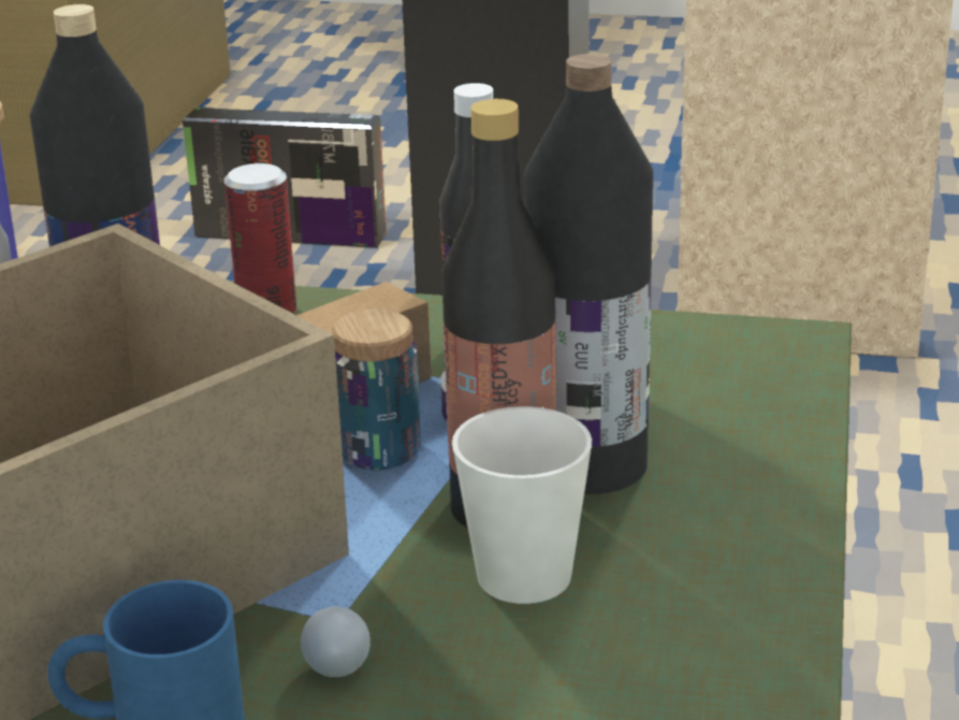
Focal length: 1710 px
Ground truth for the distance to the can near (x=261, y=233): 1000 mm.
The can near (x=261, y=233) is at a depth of 1000 mm.
